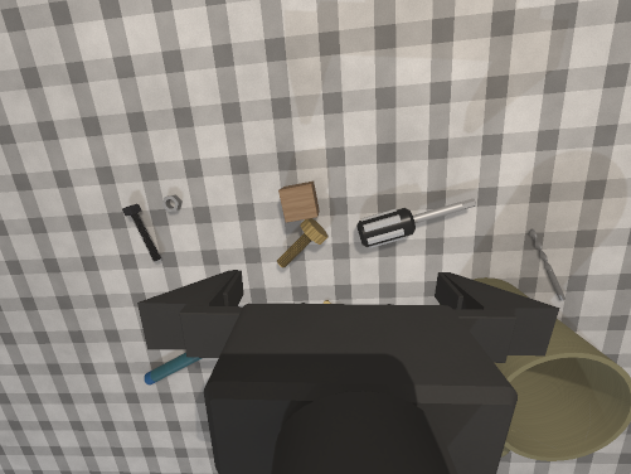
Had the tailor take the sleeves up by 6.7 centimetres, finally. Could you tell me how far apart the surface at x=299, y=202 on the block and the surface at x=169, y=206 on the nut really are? 11.8 centimetres
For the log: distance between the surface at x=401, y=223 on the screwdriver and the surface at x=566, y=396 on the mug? 16.5 centimetres
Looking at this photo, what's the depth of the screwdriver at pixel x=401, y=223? 22 centimetres
